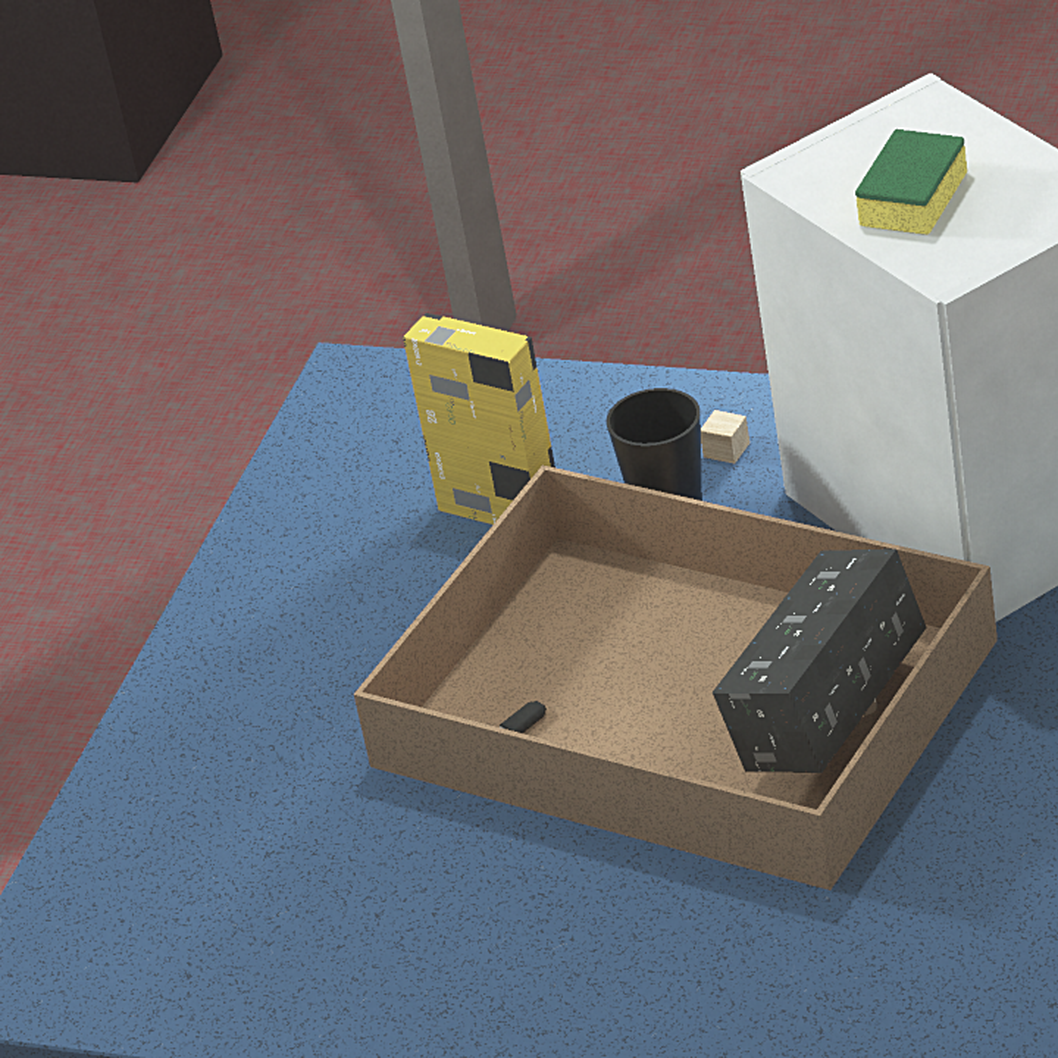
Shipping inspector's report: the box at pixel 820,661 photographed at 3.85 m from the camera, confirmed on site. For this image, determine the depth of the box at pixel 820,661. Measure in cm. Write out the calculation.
Depth ≈ 385.0 cm, as given
So the depth is 385.0 cm.
